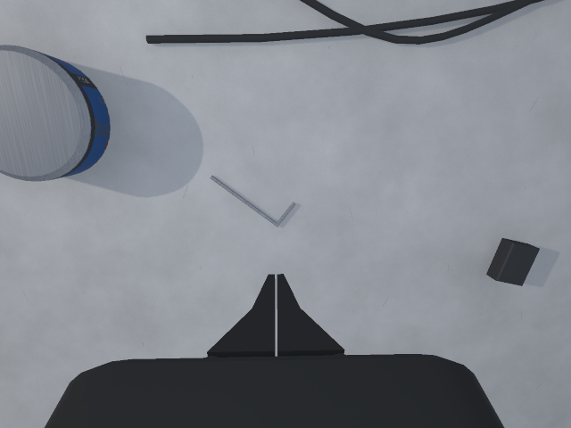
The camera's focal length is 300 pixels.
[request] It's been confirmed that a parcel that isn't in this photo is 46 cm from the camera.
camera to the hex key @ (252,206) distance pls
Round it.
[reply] 25 cm
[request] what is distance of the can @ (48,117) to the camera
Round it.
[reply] 19 cm
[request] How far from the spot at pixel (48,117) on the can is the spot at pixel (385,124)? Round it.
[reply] 24 cm
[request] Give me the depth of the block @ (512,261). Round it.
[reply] 26 cm
